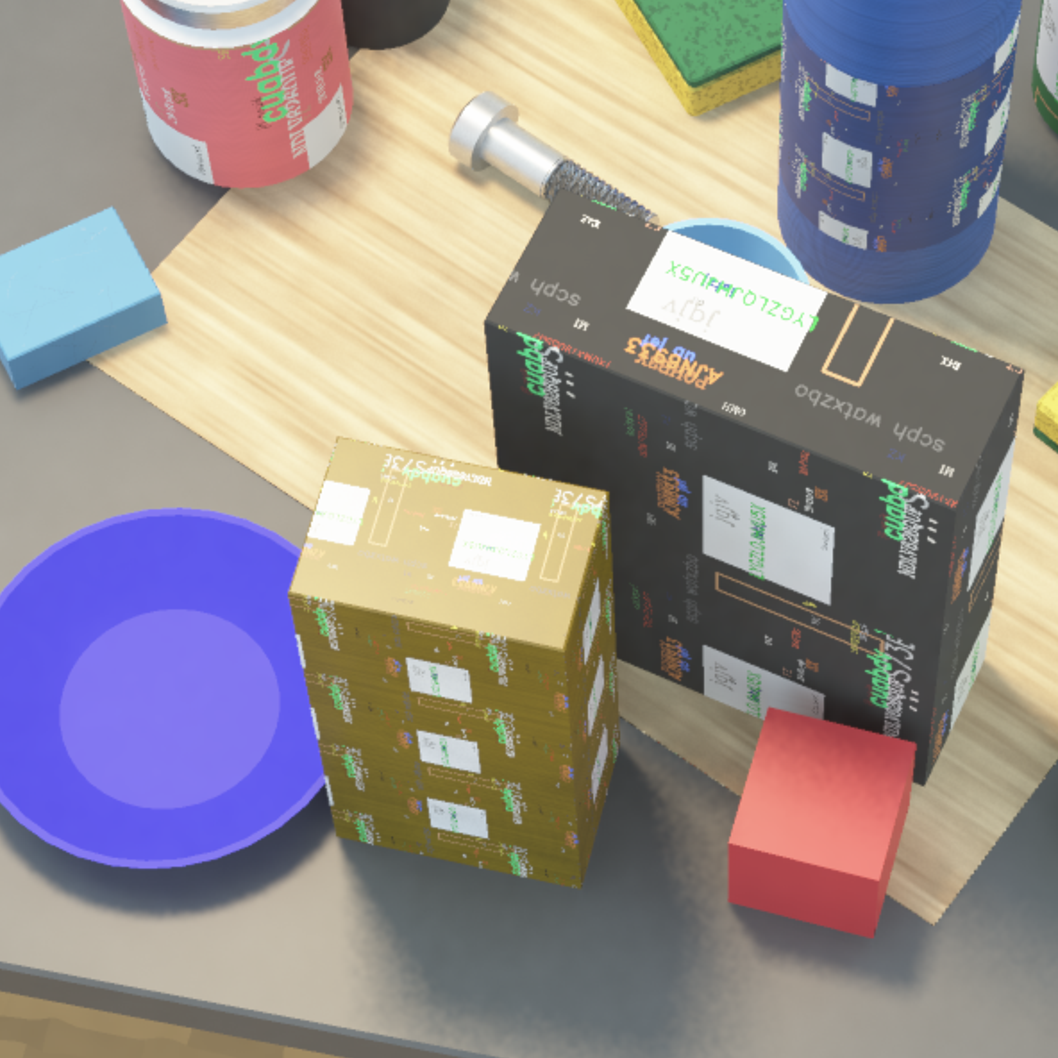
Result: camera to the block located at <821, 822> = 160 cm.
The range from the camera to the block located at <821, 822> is 160 cm.
